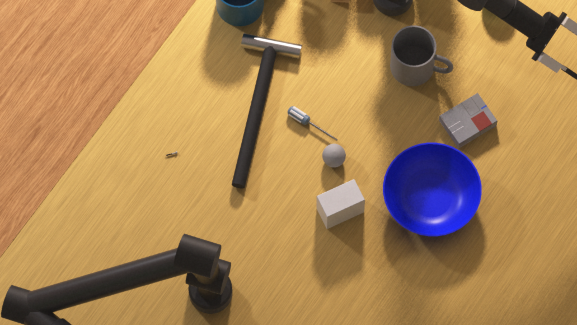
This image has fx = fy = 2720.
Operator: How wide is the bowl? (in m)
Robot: I'd estimate 0.18 m.
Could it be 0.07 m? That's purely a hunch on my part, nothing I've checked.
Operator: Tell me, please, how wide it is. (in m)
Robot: Around 0.18 m, I'd say.
